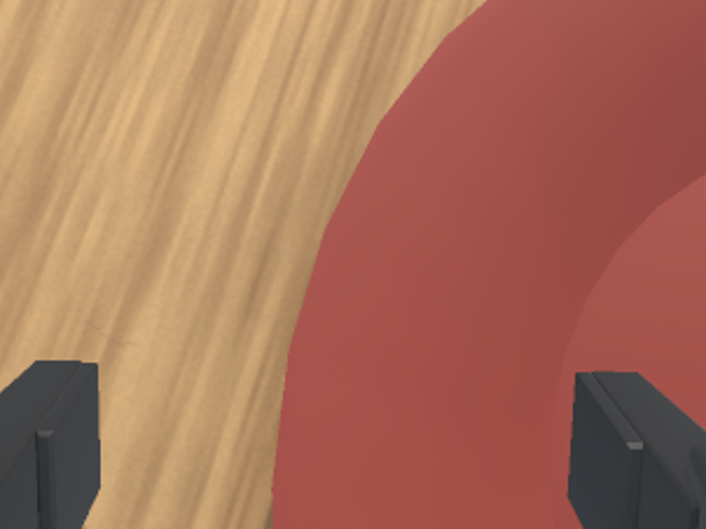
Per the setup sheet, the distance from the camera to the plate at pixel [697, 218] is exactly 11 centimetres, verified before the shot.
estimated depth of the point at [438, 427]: 9.5 centimetres
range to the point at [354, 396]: 9.1 centimetres
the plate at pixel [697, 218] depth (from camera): 11 centimetres
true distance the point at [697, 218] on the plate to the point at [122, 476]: 7.3 centimetres
